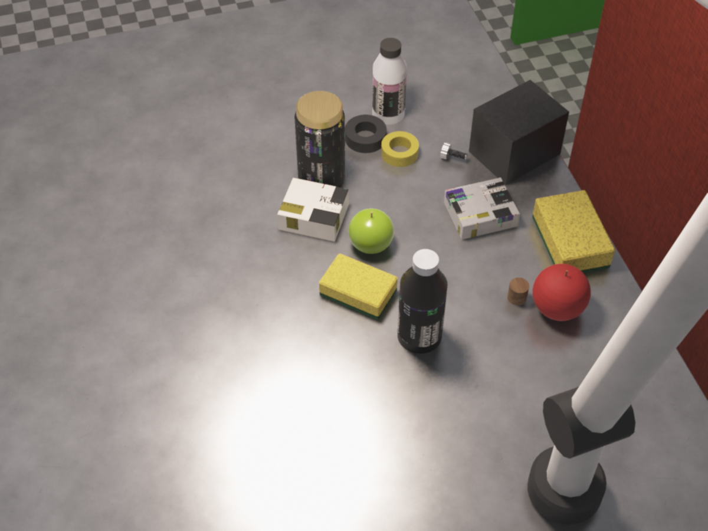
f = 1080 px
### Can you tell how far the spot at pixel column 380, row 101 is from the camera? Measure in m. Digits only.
1.59

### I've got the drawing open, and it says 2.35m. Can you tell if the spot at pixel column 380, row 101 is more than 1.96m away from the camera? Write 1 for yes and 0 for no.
1

